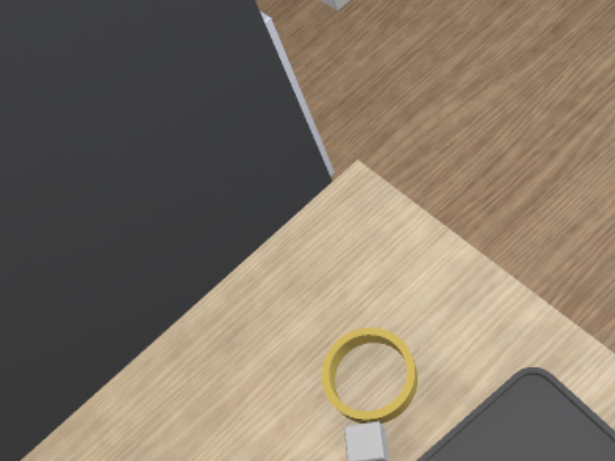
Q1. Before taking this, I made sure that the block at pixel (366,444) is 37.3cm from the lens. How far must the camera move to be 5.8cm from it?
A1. Going by the figure you gave, it's 31.5cm.

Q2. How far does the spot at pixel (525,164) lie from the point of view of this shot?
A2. Depth: 129.1cm.

